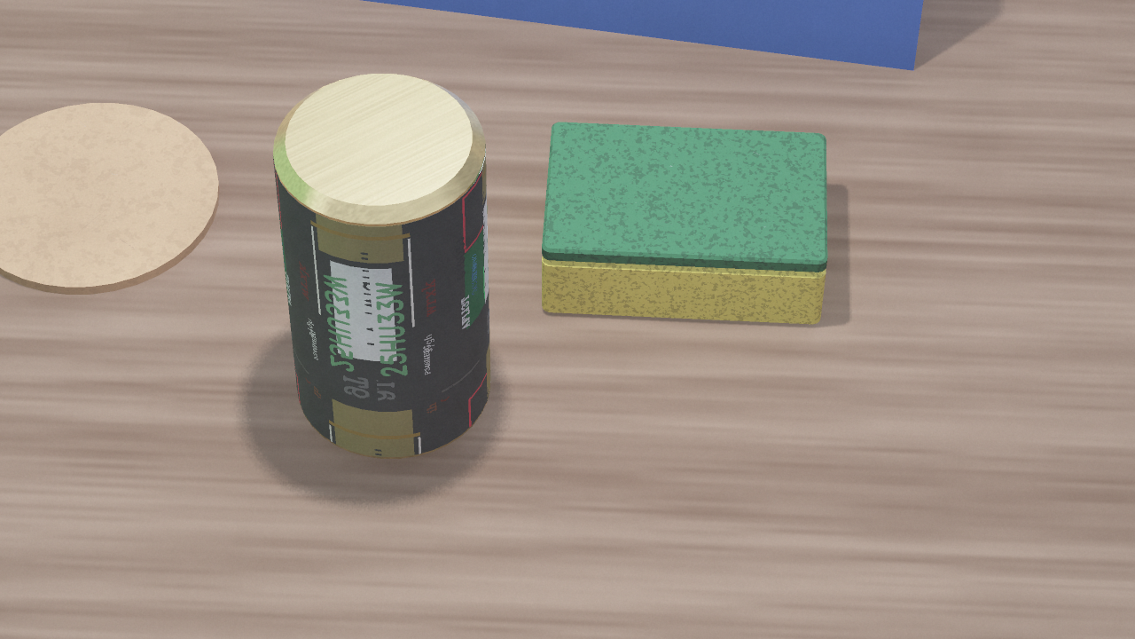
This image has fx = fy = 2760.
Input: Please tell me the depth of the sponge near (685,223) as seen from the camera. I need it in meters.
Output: 0.953
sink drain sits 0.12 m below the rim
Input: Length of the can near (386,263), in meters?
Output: 0.132
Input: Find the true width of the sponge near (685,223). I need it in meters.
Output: 0.097
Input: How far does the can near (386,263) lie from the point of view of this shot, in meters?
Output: 0.85
